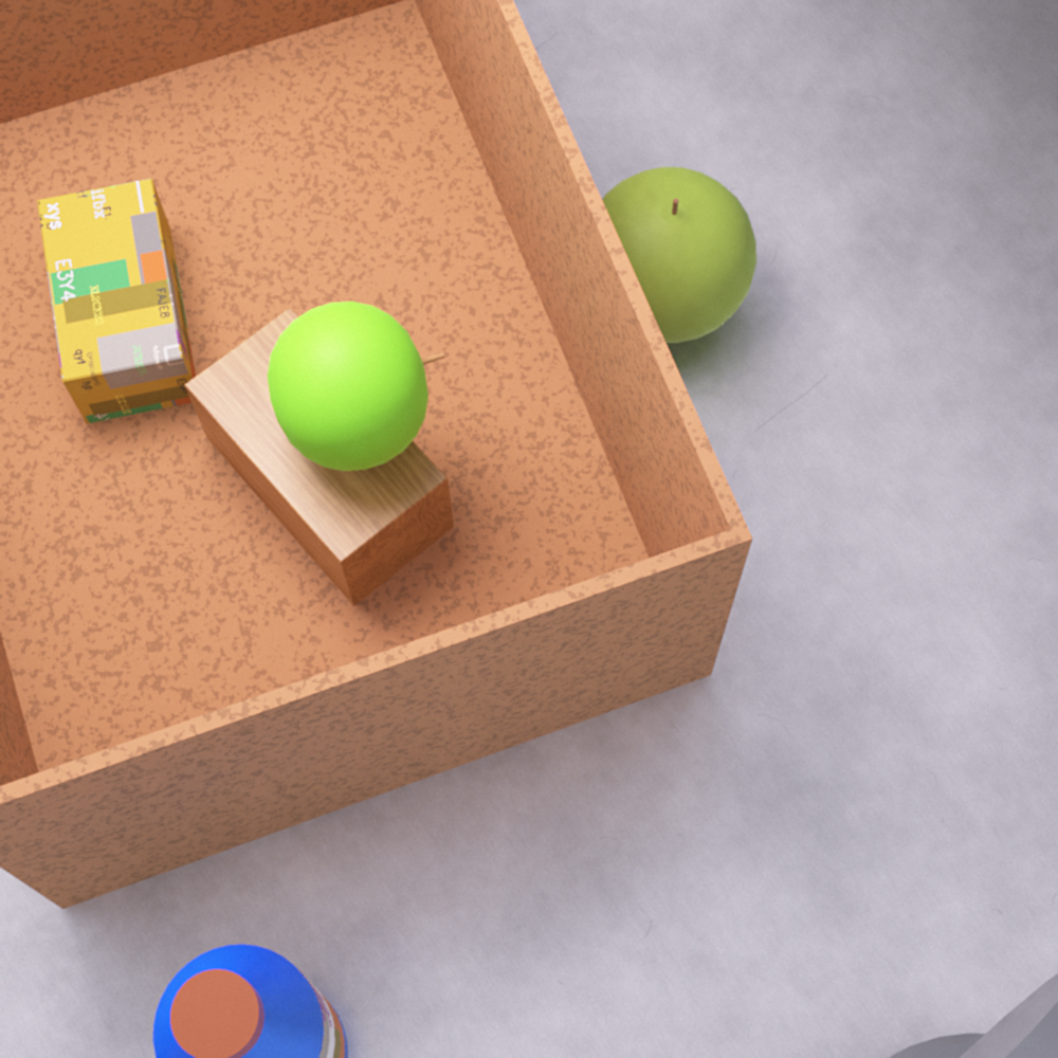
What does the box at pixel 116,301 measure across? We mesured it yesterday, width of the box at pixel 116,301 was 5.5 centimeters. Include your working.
True size ≈ 5.5 cm, as given
No estimate is needed, so the answer is 5.5 cm.
